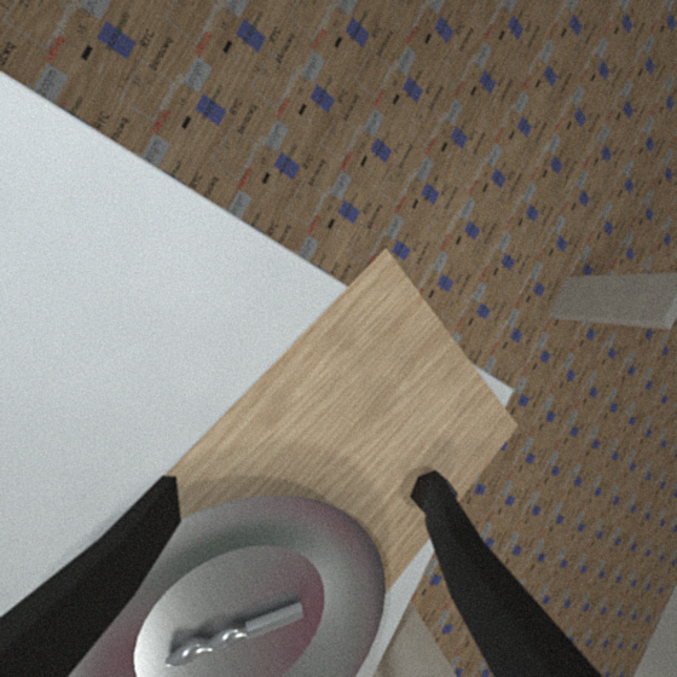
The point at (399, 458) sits 302 millimeters from the camera.
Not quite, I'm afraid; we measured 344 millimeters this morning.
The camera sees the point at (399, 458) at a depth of 344 millimeters.
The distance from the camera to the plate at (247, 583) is 295 millimeters.
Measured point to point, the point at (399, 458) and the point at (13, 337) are 349 millimeters apart.
